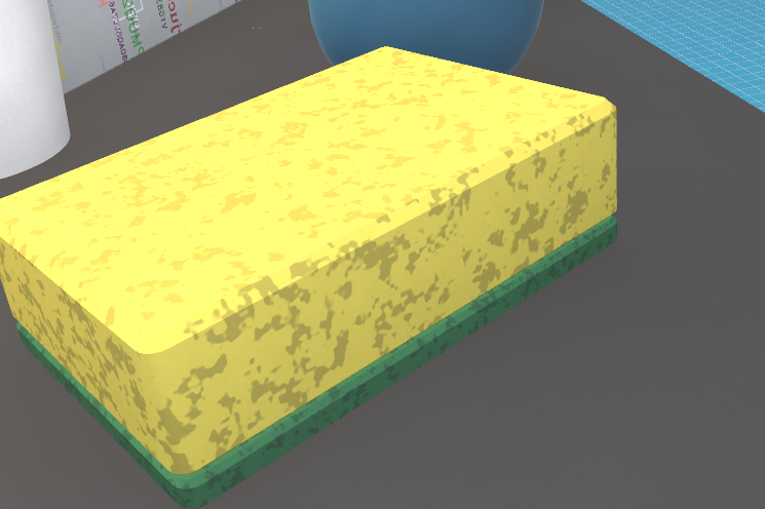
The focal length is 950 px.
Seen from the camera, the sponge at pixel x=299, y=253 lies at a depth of 14.9 centimetres.
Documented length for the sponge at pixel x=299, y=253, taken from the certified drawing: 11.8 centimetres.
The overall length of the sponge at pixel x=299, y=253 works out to 11.8 centimetres.
